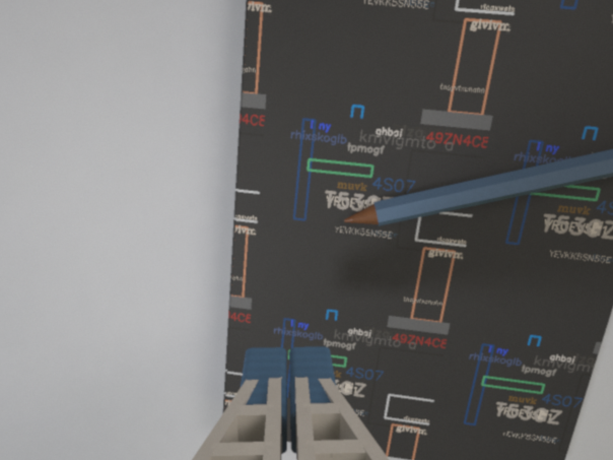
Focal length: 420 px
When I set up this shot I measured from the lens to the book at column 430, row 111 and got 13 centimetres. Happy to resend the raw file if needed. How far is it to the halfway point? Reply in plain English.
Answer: That would be 6.5 centimetres.
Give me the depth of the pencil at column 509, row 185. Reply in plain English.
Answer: The camera is 12.7 centimetres from the pencil at column 509, row 185.
